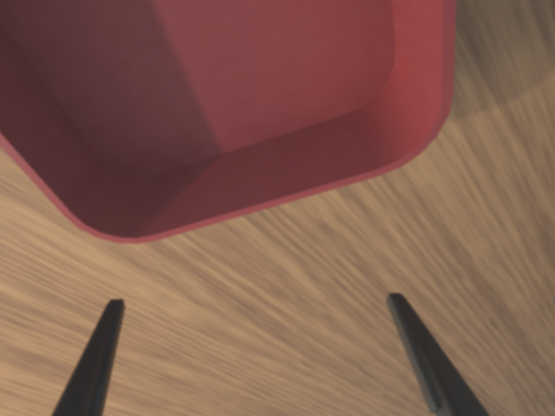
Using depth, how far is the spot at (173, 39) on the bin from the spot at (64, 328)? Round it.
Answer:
33 cm
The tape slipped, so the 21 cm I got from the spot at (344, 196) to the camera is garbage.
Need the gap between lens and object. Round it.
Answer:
31 cm
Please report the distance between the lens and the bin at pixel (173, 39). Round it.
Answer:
21 cm
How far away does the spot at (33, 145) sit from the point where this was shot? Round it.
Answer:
19 cm
